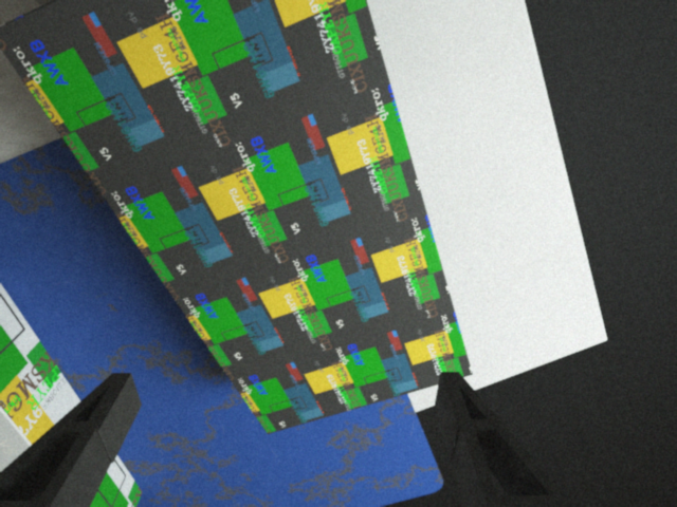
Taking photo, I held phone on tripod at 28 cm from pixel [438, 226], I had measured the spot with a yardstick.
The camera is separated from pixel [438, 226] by 28 cm.
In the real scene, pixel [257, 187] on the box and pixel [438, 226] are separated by 13 cm, point to point.
